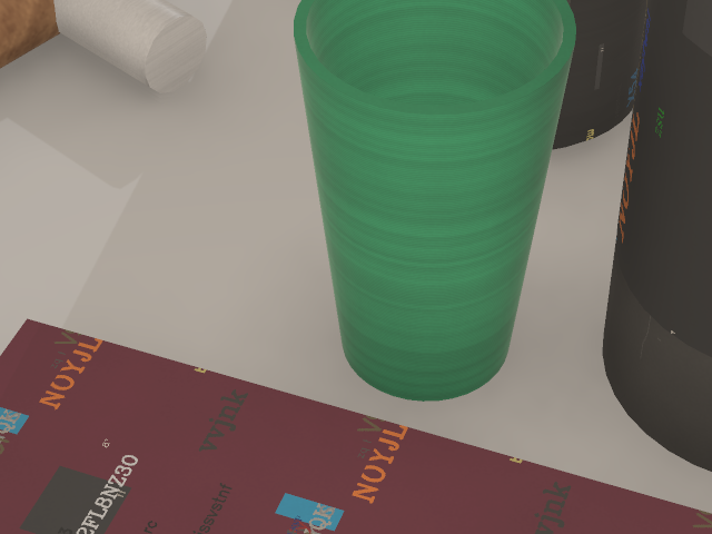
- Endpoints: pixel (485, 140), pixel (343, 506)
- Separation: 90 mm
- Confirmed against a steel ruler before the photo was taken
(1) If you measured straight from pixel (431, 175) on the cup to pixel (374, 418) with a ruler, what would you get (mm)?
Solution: 70
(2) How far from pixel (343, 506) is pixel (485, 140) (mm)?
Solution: 90
